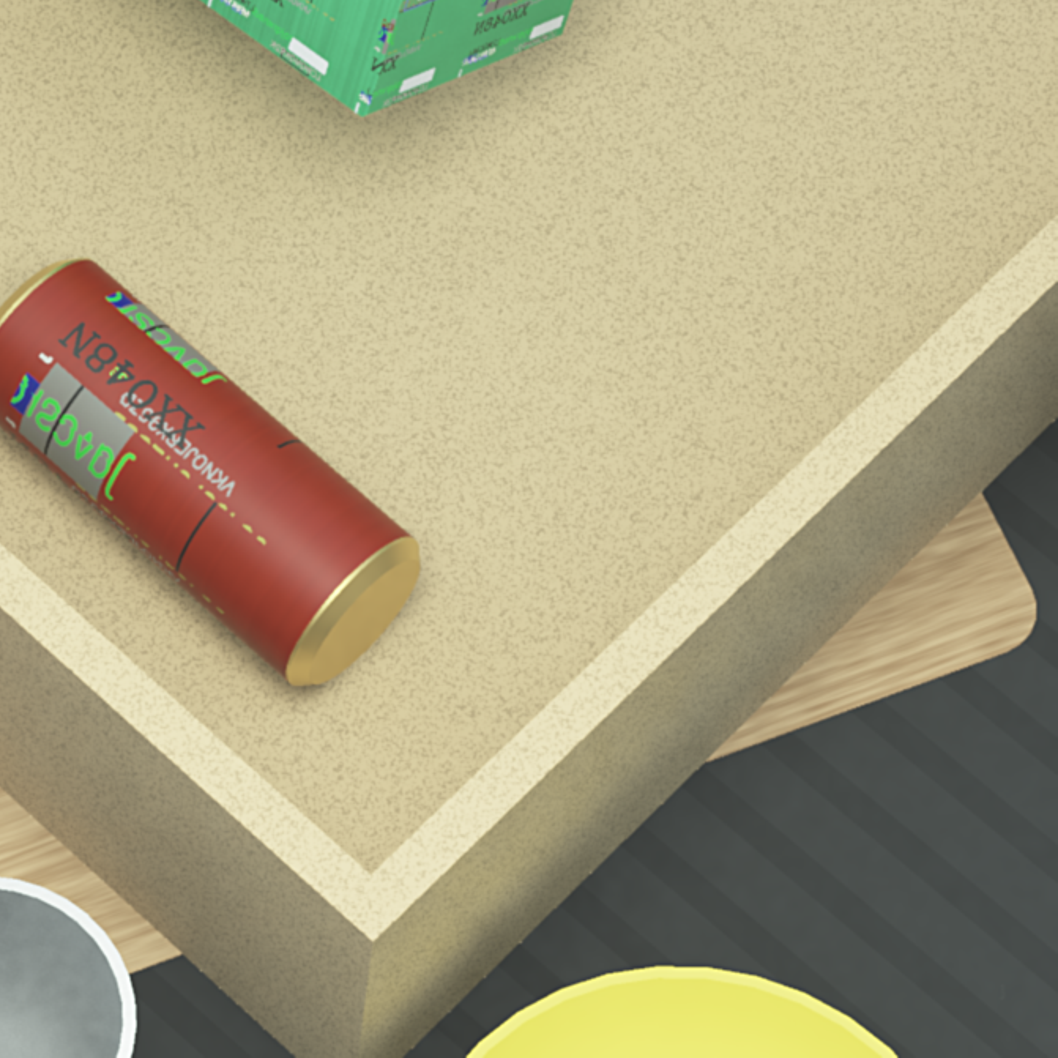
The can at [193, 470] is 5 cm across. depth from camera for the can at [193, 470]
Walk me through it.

Physical span = 5.0 cm (your figure)
Edges: (129, 539), (252, 400)
Span in the image = √((252 - 129)² + (539 - 400)²) = 186 px
Focal length ≈ 6000 px
Distance = focal length × physical span / span in the image = 6000 × 5.0 / 186 = 161.3 cm
